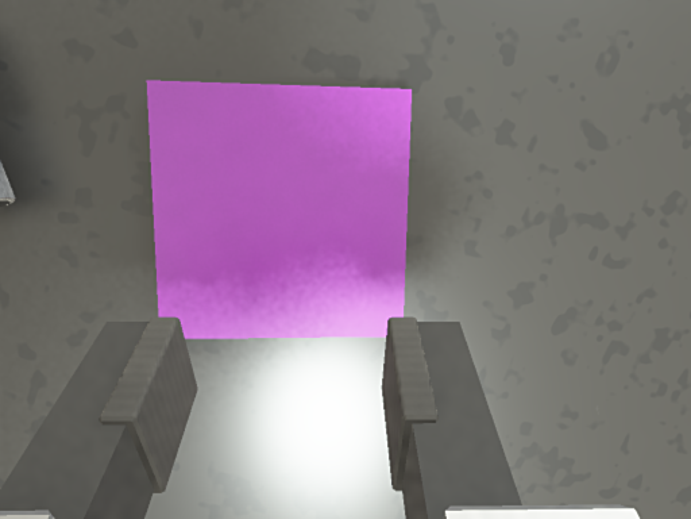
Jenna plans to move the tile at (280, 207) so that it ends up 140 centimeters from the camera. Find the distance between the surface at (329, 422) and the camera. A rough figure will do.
14 centimeters
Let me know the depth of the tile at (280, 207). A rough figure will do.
12 centimeters
